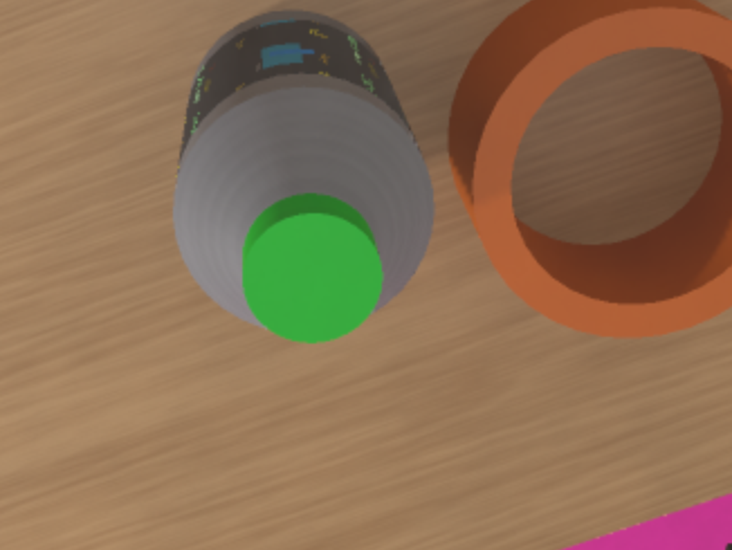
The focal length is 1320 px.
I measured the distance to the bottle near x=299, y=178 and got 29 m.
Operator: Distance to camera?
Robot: Roughly 29.4 cm. The 29 m figure must have the wrong number or unit.
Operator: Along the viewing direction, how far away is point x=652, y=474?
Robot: approximately 46.7 cm
